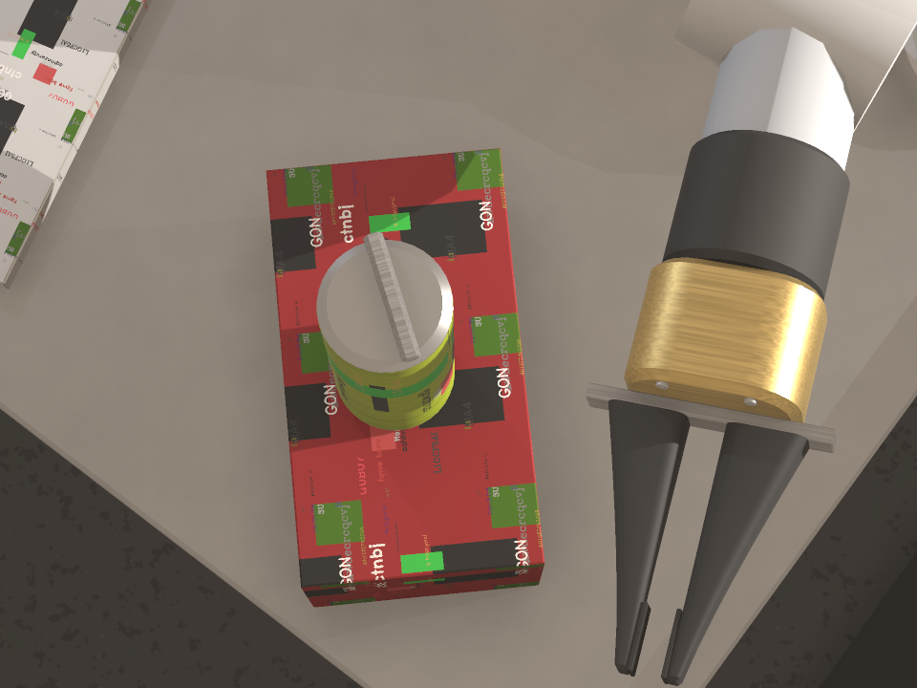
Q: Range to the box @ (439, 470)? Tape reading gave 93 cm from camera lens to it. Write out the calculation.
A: Distance ≈ 93.0 cm, as given
So the depth is 93.0 cm.
